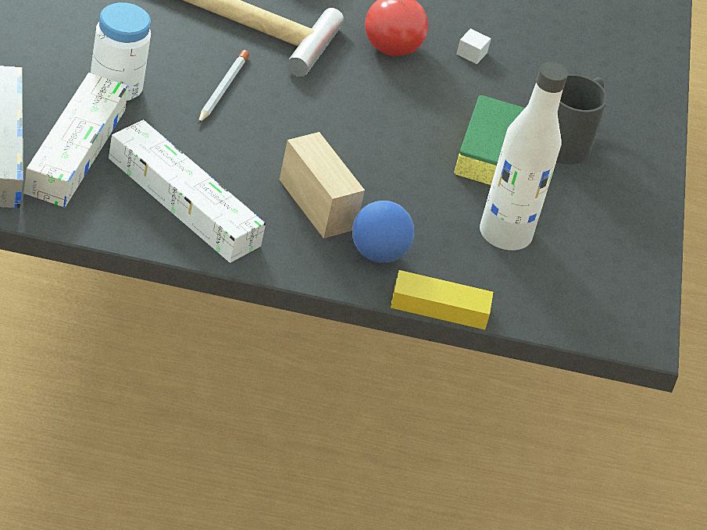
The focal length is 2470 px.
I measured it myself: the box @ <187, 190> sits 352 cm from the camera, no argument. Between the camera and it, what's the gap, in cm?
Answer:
352 cm
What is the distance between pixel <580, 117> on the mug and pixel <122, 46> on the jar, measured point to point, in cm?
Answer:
approximately 69 cm
